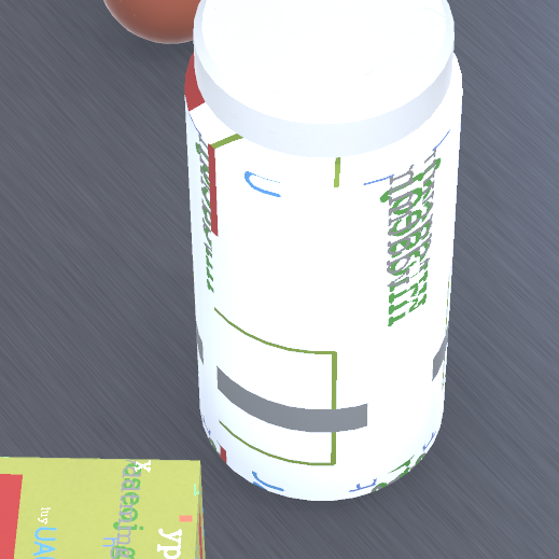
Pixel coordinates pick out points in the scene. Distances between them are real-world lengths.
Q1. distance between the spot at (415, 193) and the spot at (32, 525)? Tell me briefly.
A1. Around 0.17 metres, point to point.

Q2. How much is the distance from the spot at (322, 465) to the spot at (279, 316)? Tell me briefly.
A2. I'd say 0.059 metres.

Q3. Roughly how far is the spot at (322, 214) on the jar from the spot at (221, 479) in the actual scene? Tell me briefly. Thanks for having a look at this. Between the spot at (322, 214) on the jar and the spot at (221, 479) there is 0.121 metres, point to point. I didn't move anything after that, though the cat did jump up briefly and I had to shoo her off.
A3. I get 0.121 metres.

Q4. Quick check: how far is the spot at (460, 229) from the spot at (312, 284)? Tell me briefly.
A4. 0.14 metres

